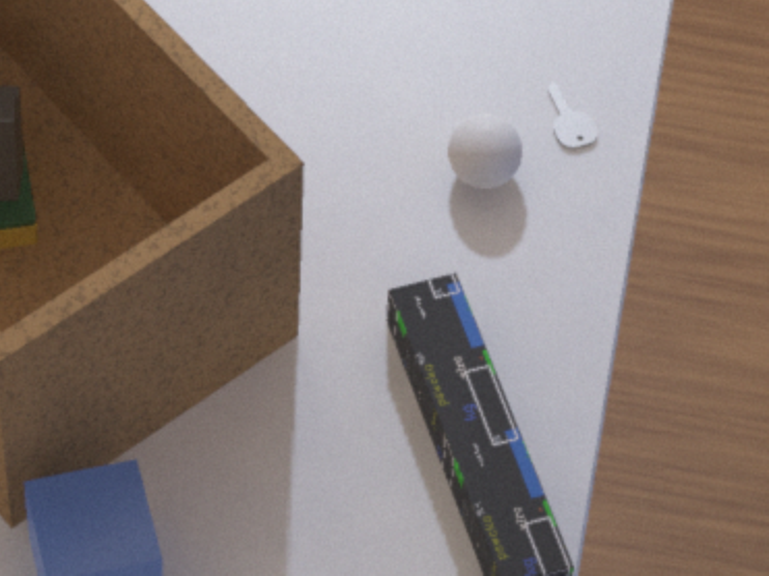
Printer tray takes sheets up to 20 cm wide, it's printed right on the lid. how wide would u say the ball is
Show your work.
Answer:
Depth ≈ 199.2 cm
Endpoints: (448, 151), (521, 151)
Size in pixels = 521 - 448 = 73 px
Focal length ≈ 3490 px
True size = depth × size in pixels / focal length = 199.2 × 73 / 3490 = 4.2 cm
